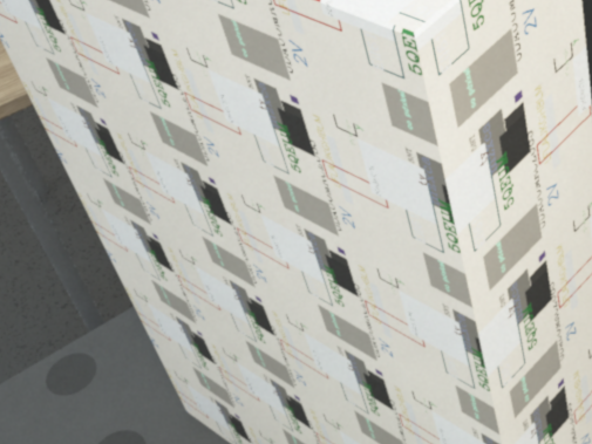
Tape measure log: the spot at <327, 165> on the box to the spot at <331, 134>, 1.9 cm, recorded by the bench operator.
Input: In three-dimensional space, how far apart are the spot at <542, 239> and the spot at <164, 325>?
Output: Straight line: 30.5 cm.
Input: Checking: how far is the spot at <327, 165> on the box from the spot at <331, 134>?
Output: I get 1.9 cm.
